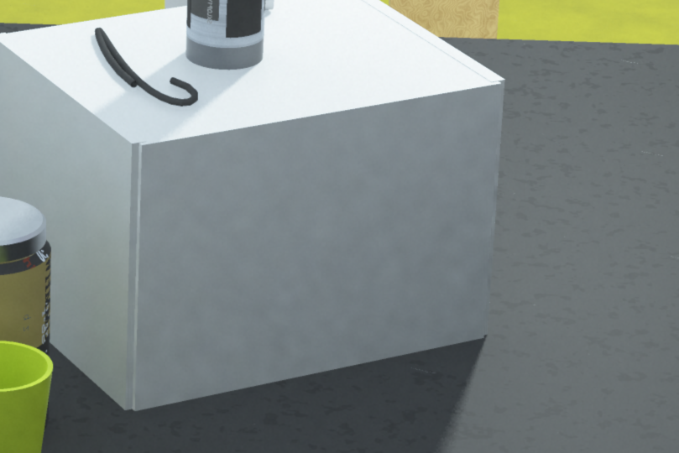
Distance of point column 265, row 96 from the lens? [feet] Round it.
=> About 8 ft
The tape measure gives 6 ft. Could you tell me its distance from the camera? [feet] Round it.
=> 6 ft
